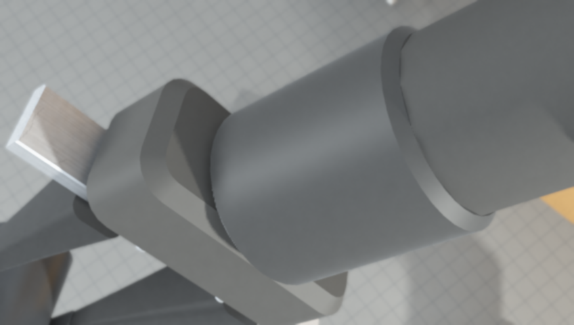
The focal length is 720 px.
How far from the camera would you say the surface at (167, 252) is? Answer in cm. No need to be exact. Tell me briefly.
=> Close to 21 cm.
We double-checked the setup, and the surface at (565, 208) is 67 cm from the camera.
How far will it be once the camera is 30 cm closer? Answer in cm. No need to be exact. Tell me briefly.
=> That comes to 37 cm.
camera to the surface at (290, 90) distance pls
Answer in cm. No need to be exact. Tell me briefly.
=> 19 cm.
